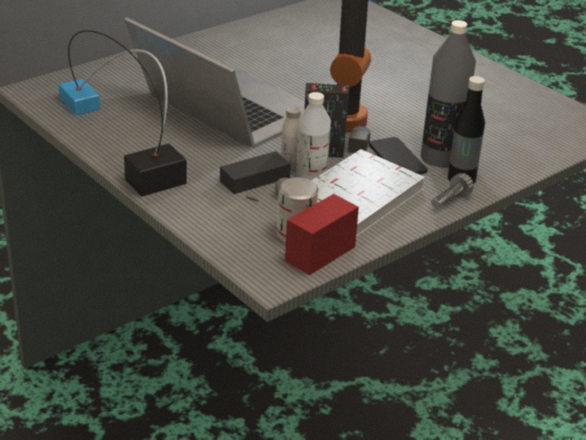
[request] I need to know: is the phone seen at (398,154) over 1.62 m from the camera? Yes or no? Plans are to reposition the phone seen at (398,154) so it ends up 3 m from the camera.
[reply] yes
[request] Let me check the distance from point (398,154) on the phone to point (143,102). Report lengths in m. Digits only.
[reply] 0.61
